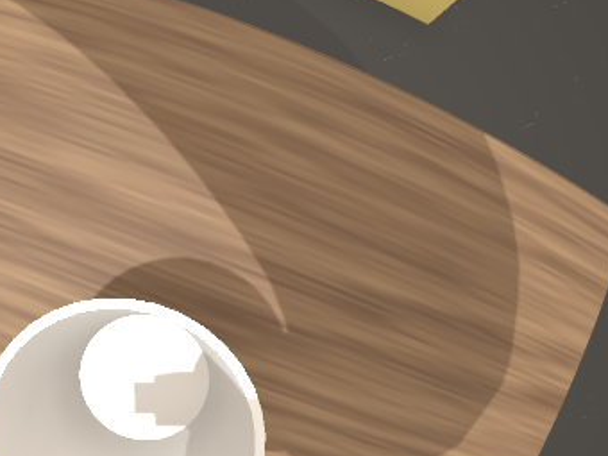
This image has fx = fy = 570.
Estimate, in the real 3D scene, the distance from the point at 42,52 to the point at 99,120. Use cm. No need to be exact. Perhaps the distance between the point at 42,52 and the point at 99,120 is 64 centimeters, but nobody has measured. The point at 42,52 and the point at 99,120 are 4 centimeters apart.
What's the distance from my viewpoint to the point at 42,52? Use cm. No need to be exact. The camera is separated from the point at 42,52 by 22 centimeters.
